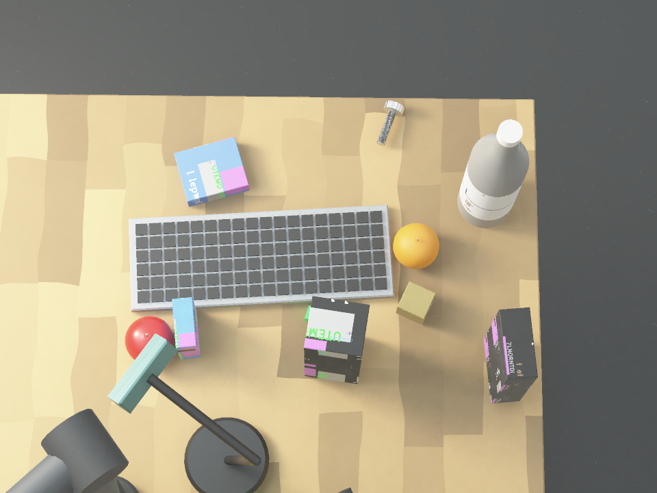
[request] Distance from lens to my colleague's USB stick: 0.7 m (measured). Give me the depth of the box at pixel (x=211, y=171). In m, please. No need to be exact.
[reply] 2.2
